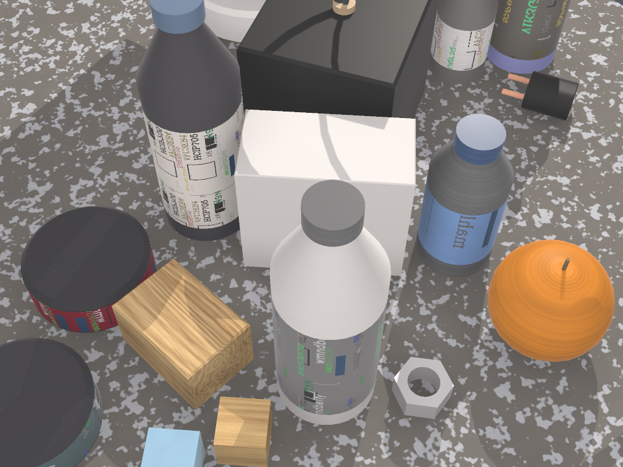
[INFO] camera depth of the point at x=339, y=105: 55.4 cm
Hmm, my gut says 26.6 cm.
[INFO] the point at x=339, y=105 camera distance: 55.4 cm
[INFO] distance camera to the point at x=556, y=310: 49.1 cm
